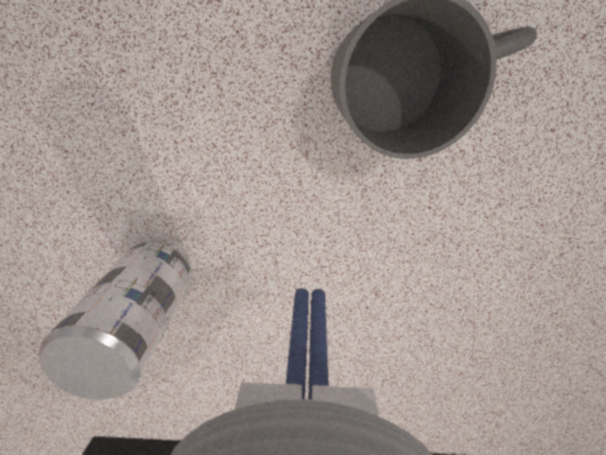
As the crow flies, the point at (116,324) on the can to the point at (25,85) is 20.1 centimetres.
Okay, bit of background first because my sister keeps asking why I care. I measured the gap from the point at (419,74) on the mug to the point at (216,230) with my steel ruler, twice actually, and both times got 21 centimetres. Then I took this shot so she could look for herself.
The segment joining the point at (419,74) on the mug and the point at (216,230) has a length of 21 centimetres.
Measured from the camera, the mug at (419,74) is 25 centimetres away.
